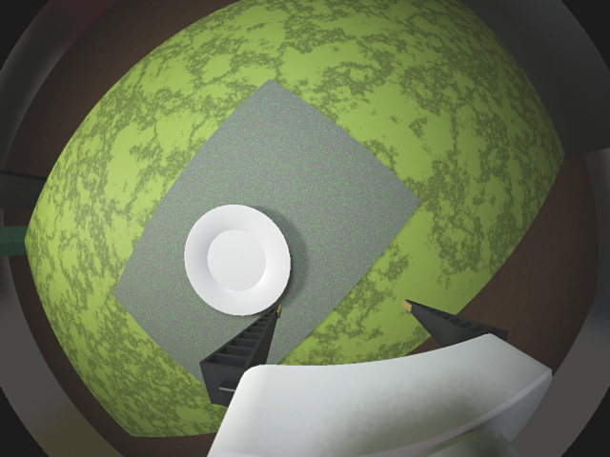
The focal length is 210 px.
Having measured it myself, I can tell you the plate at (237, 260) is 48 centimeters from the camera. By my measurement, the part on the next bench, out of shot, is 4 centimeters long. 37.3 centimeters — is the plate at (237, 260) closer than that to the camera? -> no
